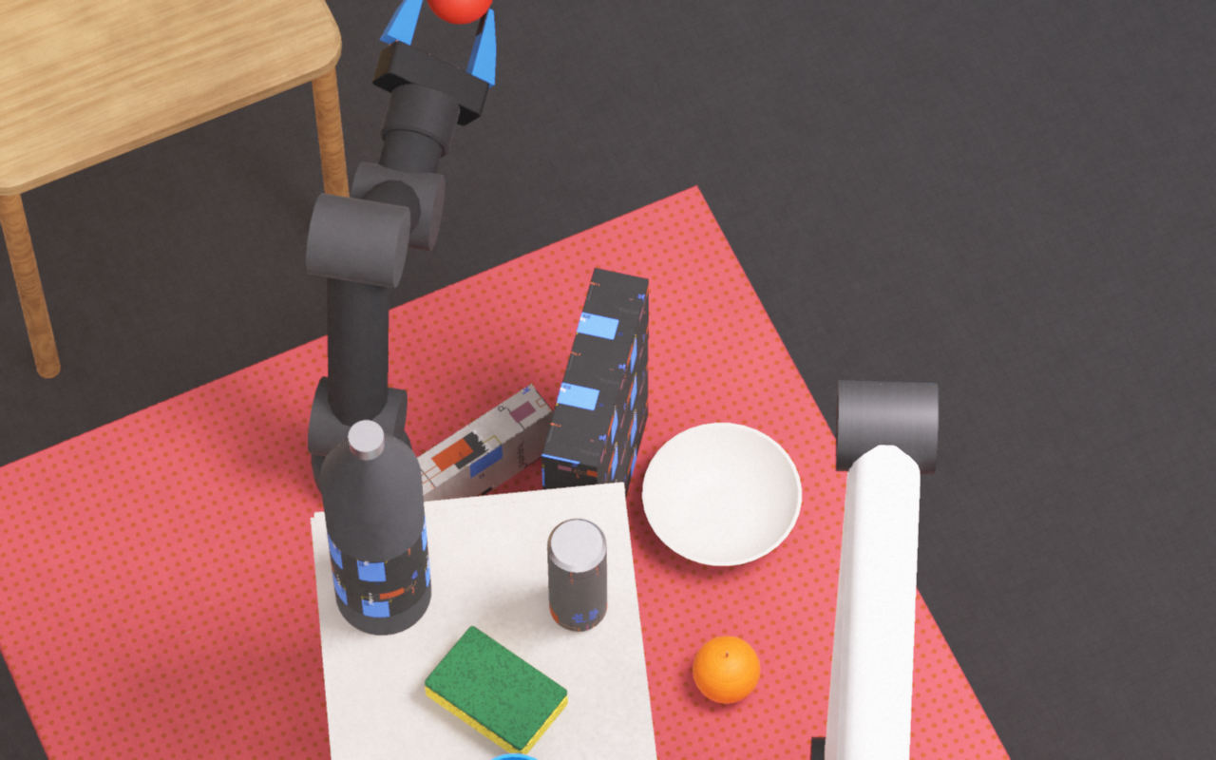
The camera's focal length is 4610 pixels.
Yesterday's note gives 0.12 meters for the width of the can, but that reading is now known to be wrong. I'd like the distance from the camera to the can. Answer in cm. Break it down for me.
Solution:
Actual size ≈ 5.1 cm
Edge pixels: (548, 575), (606, 574)
Size in pixels = √((606 − 548)² + (575 − 574)²) = 58 px
Distance = focal length × actual size ÷ size in pixels = 4610 × 5.1 ÷ 58 = 405.4 cm
